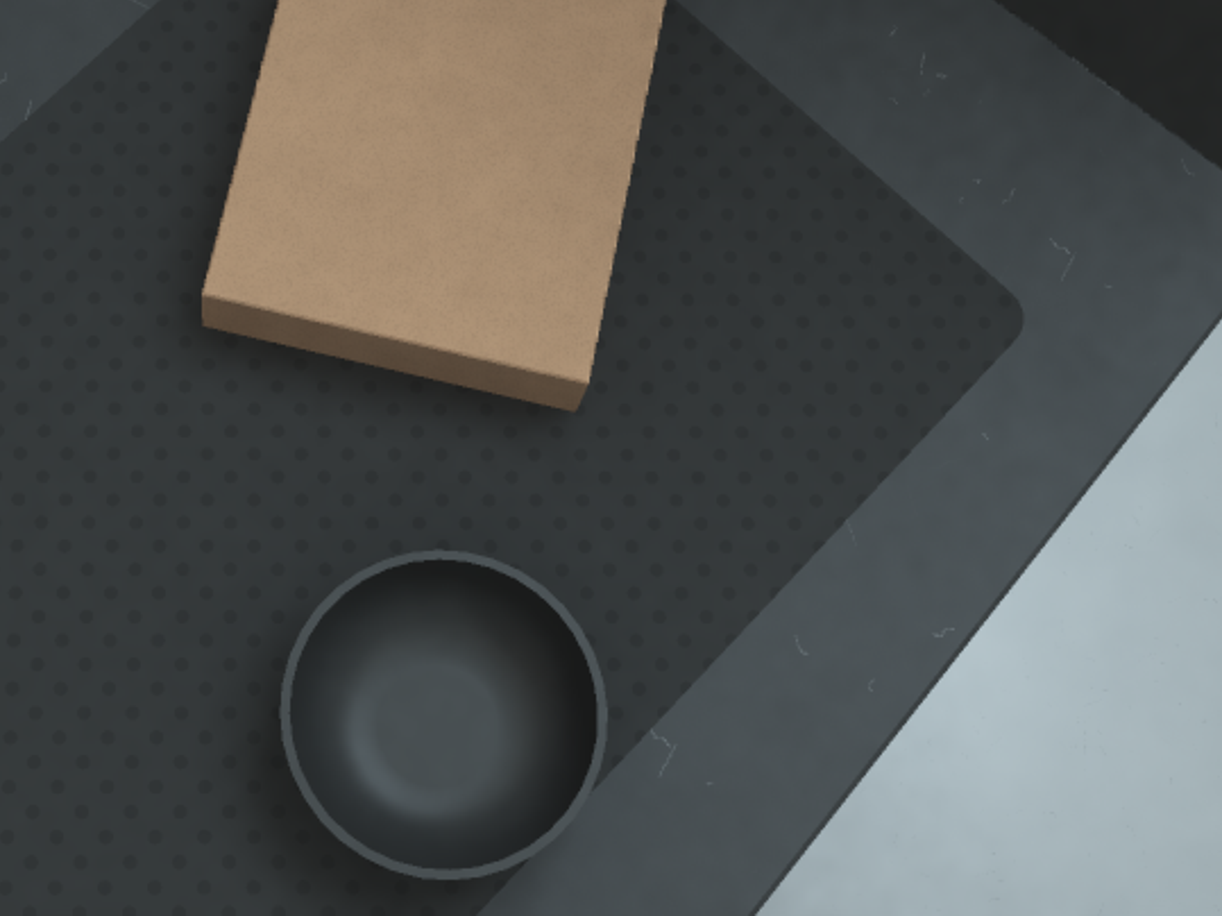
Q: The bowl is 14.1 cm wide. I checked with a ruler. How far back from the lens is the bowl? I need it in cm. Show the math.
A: Physical size ≈ 14.1 cm (given)
Endpoints: (282, 715), (606, 715)
Size in pixels = 606 - 282 = 324 px
Focal length ≈ 2620 px
Distance = focal length × physical size / size in pixels = 2620 × 14.1 / 324 = 114.0 cm
